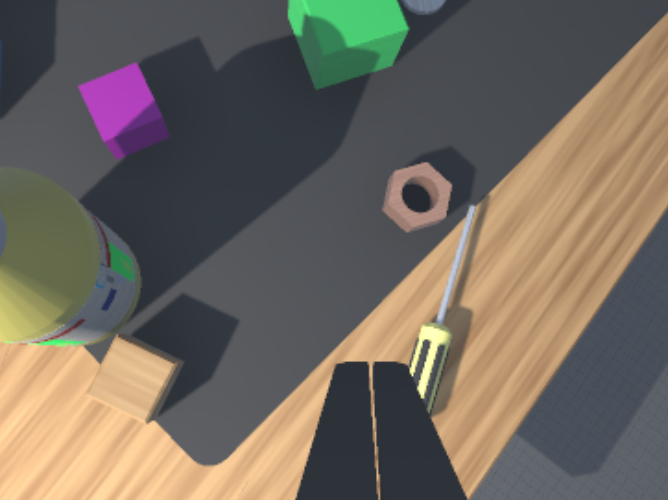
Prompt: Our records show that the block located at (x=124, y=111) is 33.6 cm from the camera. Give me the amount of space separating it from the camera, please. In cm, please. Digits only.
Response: 33.6

